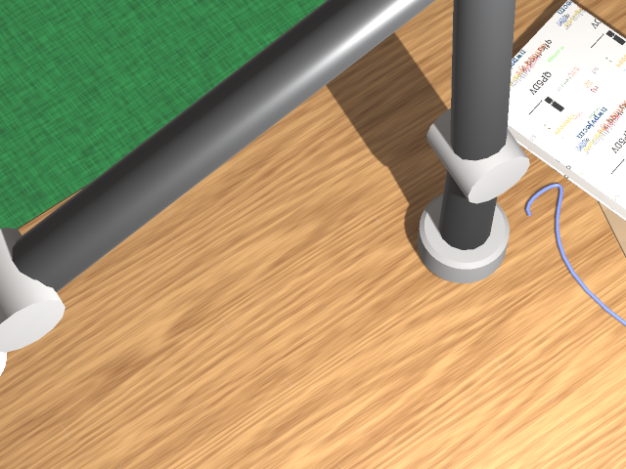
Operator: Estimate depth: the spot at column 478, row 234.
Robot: Measured from the camera, the spot at column 478, row 234 is 2.14 m away.
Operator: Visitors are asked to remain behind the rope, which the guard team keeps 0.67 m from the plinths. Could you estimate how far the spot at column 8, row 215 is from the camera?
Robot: The spot at column 8, row 215 is at a depth of 3.13 m.
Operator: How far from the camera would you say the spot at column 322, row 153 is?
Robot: In camera coordinates, the spot at column 322, row 153 has a depth of 2.24 m.
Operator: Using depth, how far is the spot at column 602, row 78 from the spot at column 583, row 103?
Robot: The Euclidean distance from the spot at column 602, row 78 to the spot at column 583, row 103 measures 0.03 m.
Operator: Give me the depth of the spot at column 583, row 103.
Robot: The spot at column 583, row 103 sits 2.24 m from the camera.
